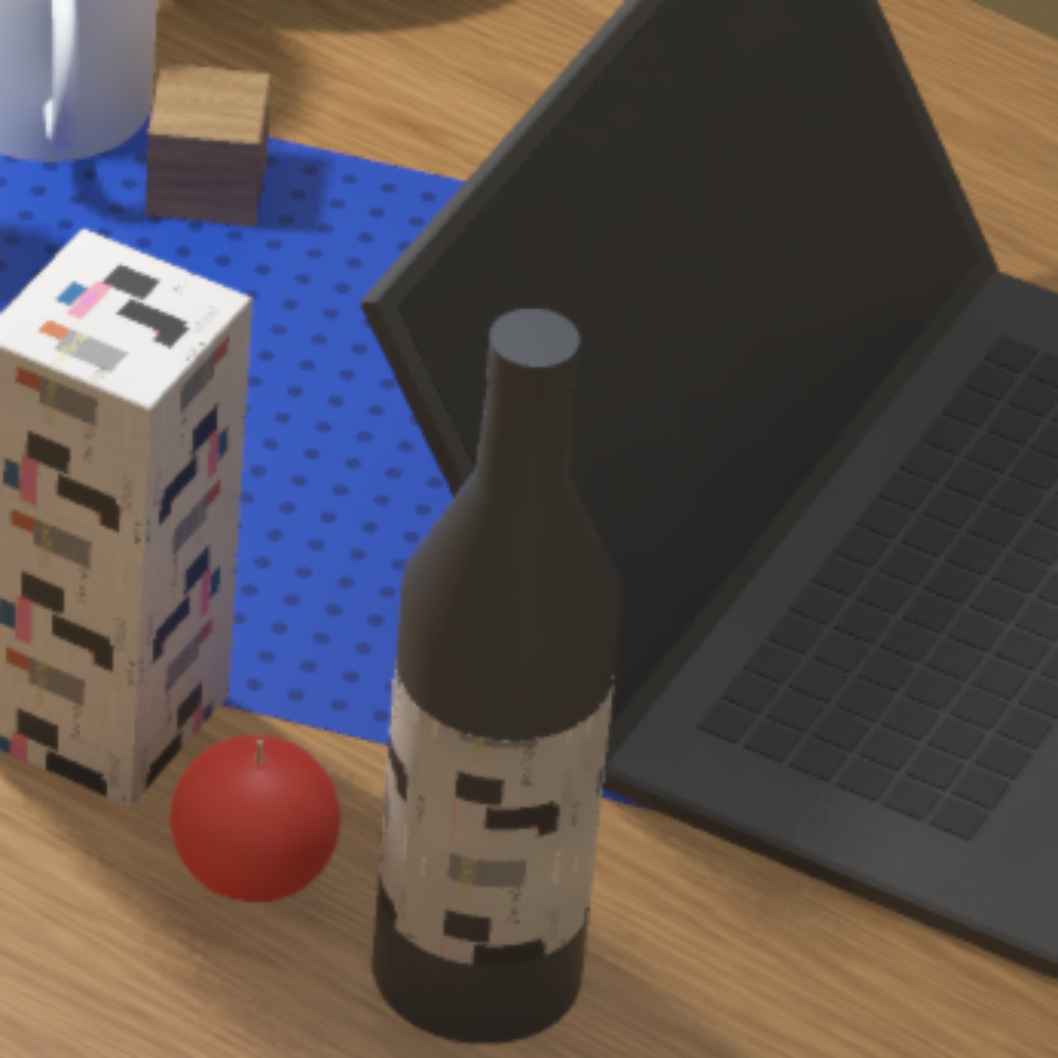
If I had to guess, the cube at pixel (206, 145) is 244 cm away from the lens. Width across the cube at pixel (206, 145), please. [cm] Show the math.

Depth ≈ 309.6 cm
Edges: (147, 138), (263, 150)
Span in the image = √((263 - 147)² + (150 - 138)²) = 117 px
Focal length ≈ 7770 px
Actual span = depth · span in the image / focal length = 309.6 · 117 / 7770 = 4.7 cm
